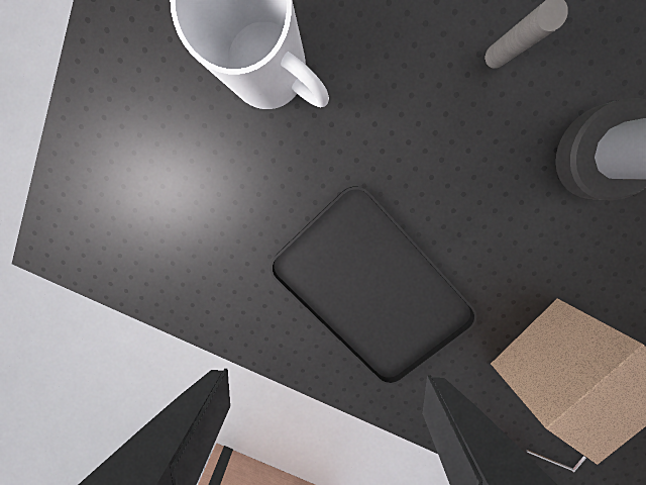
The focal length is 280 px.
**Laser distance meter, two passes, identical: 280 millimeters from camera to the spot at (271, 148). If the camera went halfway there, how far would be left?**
140 millimeters.

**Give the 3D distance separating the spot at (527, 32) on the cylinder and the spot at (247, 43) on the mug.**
228 millimeters.

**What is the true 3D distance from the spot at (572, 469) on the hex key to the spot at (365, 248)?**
400 millimeters.

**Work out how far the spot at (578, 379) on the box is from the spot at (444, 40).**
326 millimeters.

